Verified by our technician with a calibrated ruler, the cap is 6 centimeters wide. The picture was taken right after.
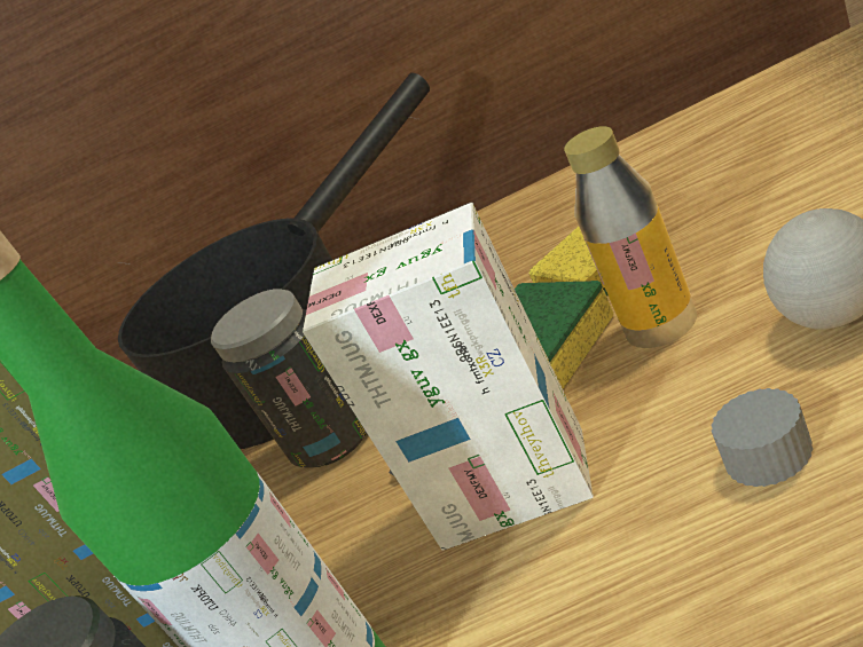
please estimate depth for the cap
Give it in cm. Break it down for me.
Physical size ≈ 6.0 cm (your figure)
Endpoints: (719, 453), (805, 421)
Size in pixels = √((805 - 719)² + (453 - 421)²) = 92 px
Focal length ≈ 1110 px
Distance from the camera = focal length × physical size / size in pixels = 1110 × 6.0 / 92 = 72.4 cm
